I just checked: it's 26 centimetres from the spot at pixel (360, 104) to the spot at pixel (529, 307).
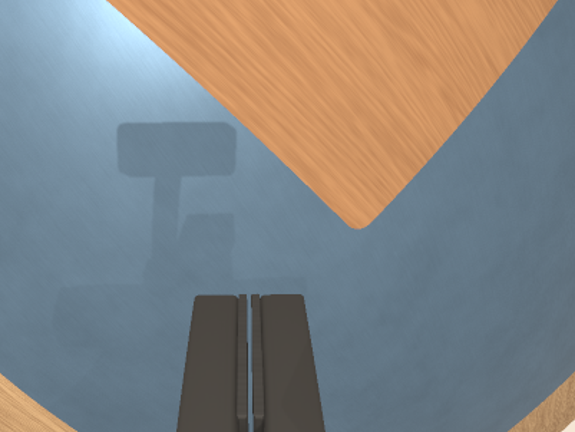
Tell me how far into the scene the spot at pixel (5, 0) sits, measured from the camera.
12.6 centimetres
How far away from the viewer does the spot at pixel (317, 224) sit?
21.2 centimetres
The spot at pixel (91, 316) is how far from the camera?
19.7 centimetres
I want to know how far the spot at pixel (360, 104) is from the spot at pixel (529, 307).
26 centimetres
